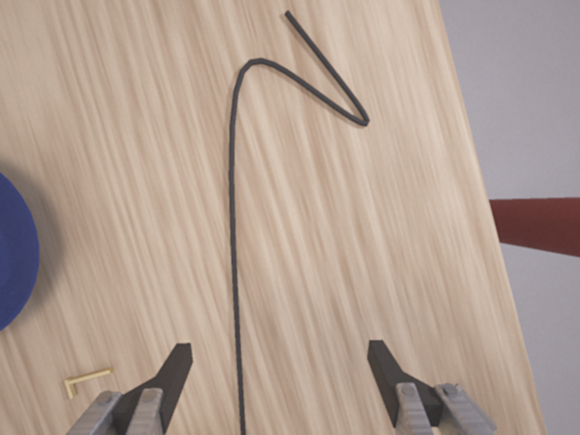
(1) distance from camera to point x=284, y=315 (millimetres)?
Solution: 237 mm.
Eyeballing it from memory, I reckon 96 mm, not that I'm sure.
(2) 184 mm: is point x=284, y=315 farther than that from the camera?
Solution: Yes.
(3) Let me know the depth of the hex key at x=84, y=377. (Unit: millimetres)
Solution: 235 mm.
